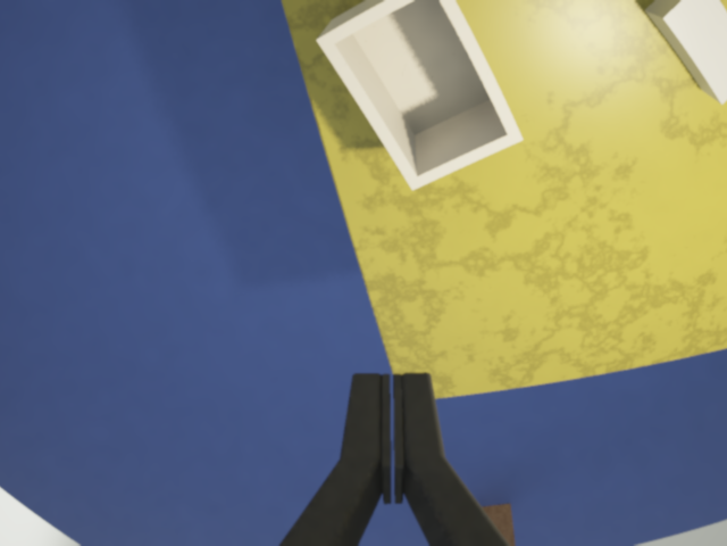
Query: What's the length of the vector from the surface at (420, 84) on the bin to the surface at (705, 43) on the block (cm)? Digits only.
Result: 21.9
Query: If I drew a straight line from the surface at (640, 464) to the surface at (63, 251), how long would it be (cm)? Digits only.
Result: 300.8
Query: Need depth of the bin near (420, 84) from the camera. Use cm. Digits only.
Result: 33.8
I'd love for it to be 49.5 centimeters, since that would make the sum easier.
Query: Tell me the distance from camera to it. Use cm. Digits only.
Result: 33.8
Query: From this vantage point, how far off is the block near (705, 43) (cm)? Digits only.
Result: 26.3
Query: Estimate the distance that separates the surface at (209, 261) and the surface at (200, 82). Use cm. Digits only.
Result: 59.9
